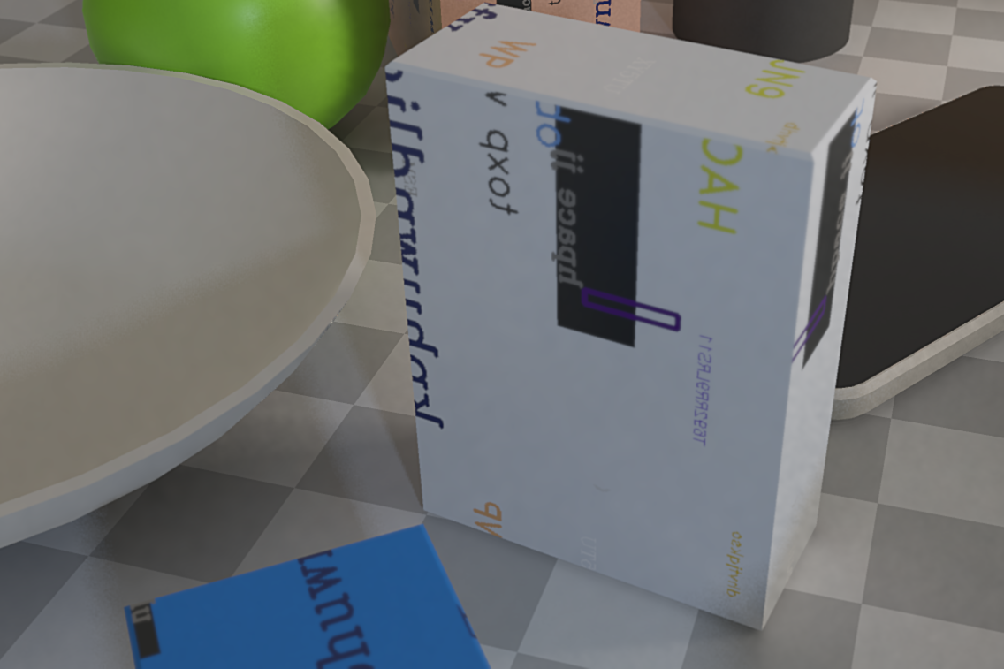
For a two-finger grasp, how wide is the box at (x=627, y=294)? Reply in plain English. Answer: 72 millimetres or so.
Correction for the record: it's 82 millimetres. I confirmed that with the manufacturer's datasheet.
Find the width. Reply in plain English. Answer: 82 millimetres wide.
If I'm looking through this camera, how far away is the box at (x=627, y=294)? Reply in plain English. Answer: Depth: 227 millimetres.
